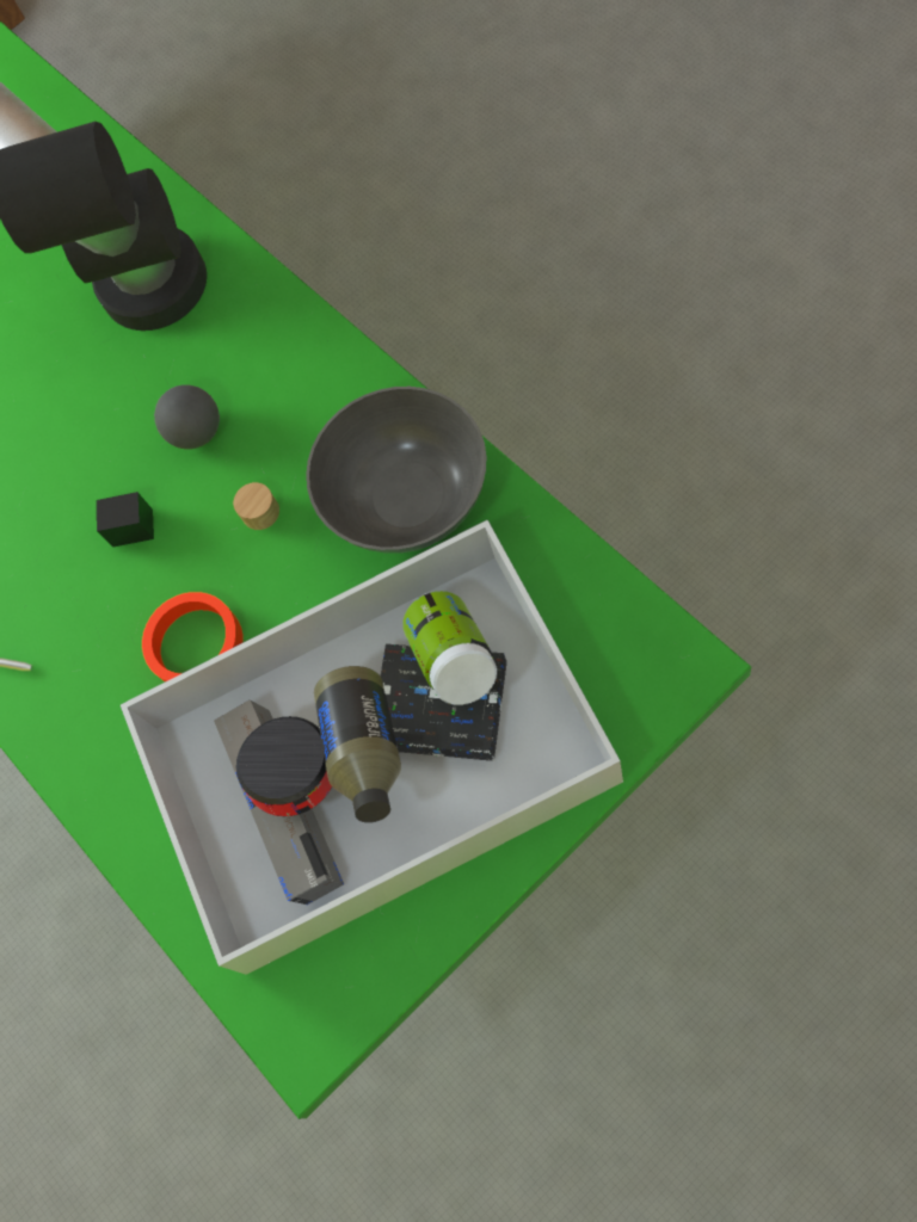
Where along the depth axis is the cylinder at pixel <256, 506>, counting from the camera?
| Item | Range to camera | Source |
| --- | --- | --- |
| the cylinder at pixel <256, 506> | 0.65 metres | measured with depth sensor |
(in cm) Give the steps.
Distance from the camera ≈ 65.0 cm, as given
No estimate is needed, so the answer is 65.0 cm.
